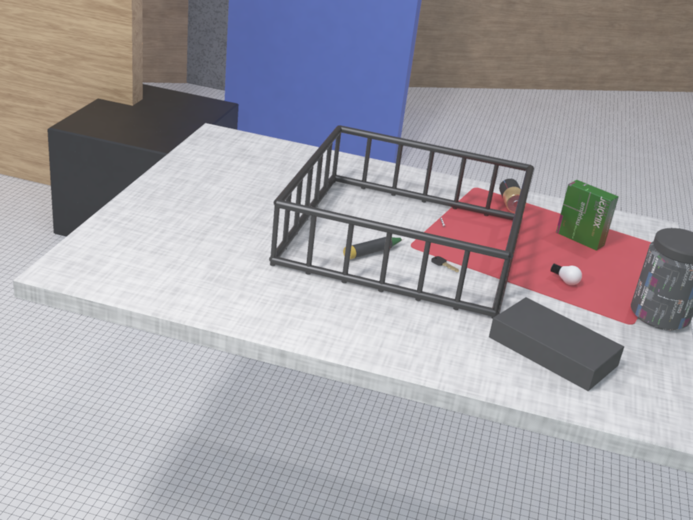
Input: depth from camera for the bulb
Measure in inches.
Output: 49.2 inches
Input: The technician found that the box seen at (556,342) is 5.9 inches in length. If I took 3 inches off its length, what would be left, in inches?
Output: 2.9 inches
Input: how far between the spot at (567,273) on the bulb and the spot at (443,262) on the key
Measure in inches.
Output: 6.9 inches
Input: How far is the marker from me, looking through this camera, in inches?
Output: 49.8 inches
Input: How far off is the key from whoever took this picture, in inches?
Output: 50.1 inches
